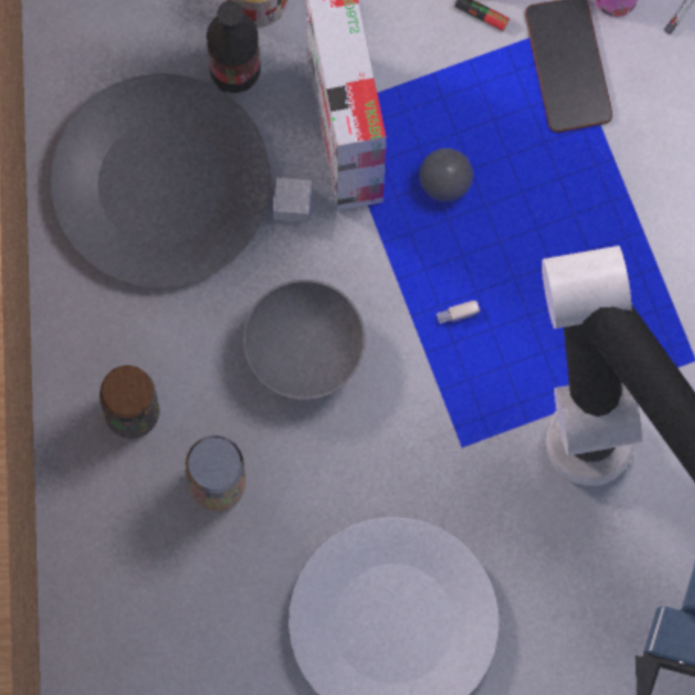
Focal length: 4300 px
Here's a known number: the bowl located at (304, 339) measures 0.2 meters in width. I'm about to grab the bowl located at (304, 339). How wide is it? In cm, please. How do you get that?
Real size ≈ 20.0 cm (given)
There's nothing to calculate: the width is 20.0 cm.
